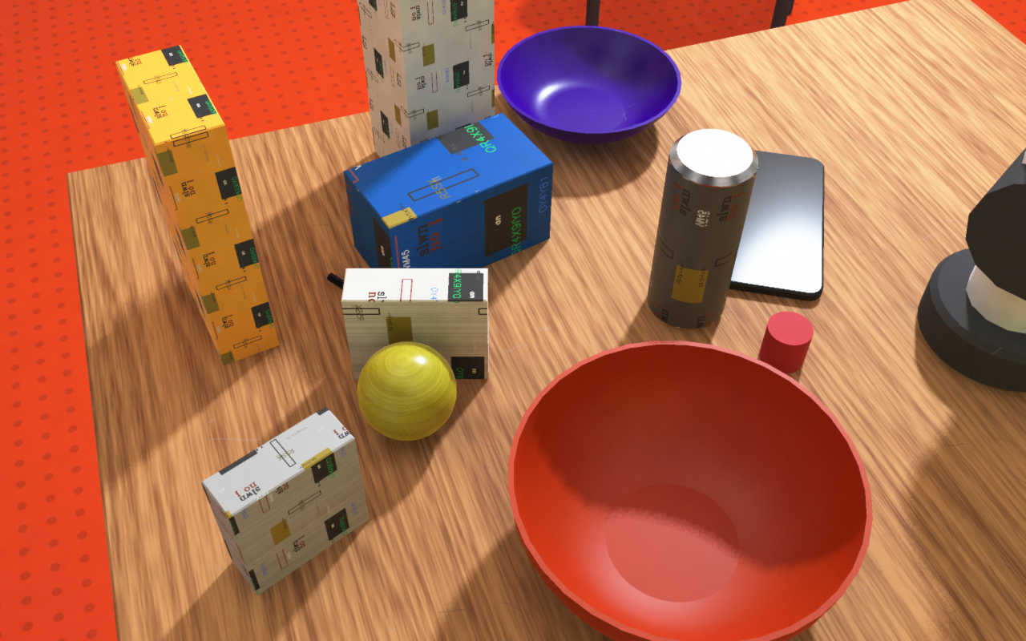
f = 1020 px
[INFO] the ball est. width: 0.058 meters.
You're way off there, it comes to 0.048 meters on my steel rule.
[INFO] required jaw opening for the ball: 0.048 meters.
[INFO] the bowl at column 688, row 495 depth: 0.496 meters.
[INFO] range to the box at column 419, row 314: 0.509 meters.
